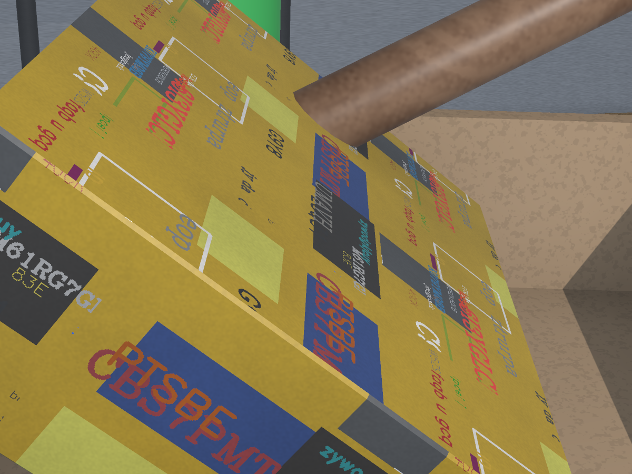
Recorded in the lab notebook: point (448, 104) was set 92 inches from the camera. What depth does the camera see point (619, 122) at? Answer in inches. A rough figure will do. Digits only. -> 12
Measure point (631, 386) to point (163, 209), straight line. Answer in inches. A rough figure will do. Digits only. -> 7
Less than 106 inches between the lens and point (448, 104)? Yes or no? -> Yes
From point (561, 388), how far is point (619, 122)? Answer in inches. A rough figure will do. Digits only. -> 3
